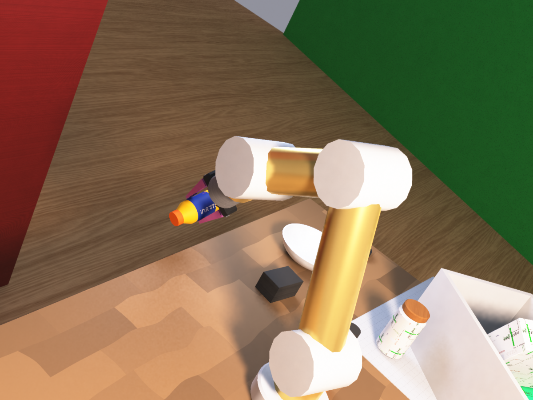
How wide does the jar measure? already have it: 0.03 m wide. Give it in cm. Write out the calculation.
True size: about 3.0 cm (given)
There's nothing to calculate: the width is 3.0 cm.
